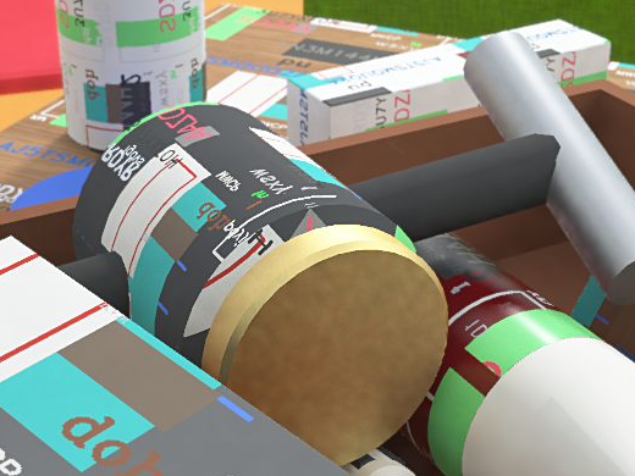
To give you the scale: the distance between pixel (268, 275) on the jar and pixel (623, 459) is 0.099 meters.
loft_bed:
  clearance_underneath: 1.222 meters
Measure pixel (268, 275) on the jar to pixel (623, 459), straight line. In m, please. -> 0.099 meters, as you mentioned.
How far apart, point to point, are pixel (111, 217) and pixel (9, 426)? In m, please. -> I get 0.135 meters.
